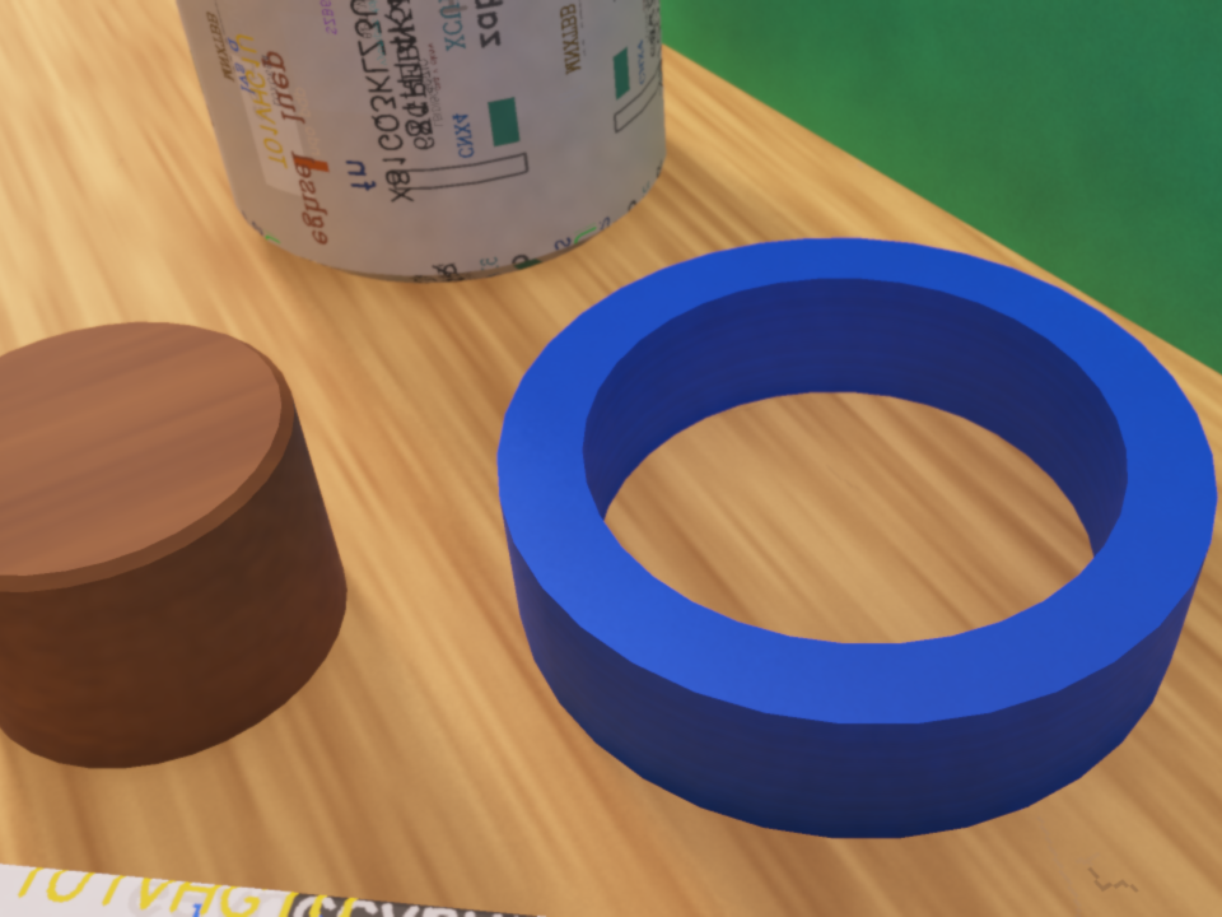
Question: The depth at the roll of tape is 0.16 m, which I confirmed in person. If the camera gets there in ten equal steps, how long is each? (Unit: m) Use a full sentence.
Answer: That comes to 0.016 m.

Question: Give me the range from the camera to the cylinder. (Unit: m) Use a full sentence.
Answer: The z-distance from the camera to the cylinder is 0.161 m.

